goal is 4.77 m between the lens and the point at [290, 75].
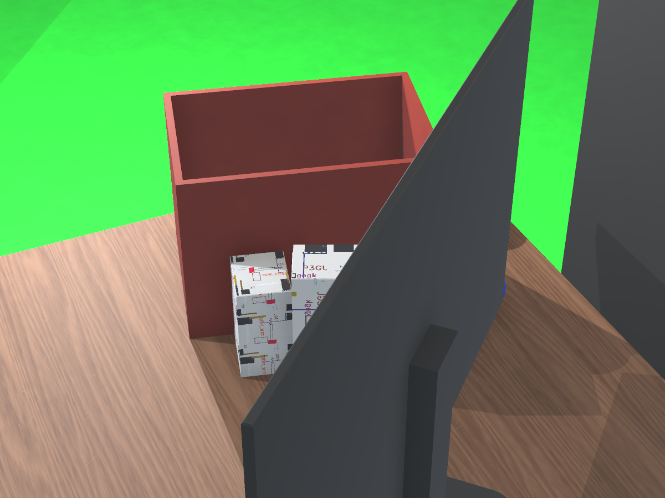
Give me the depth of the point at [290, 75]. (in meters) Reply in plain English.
The camera depth at the point at [290, 75] is 3.25 m.
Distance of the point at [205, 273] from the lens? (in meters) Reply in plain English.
The camera is separated from the point at [205, 273] by 1.43 m.
